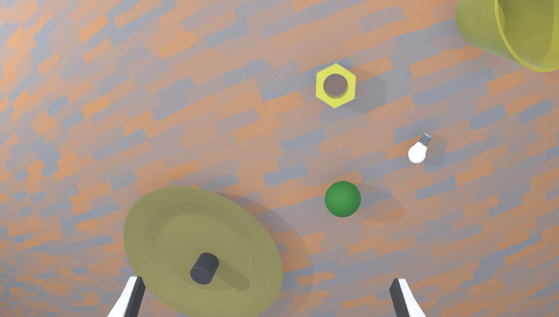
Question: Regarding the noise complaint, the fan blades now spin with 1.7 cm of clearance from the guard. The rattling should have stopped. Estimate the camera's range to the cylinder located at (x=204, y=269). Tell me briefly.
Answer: Looks like 39 cm.

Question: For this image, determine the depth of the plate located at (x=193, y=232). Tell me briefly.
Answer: Roughly 42 cm.

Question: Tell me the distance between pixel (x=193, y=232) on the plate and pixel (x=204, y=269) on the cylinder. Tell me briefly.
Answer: Straight line: 5 cm.

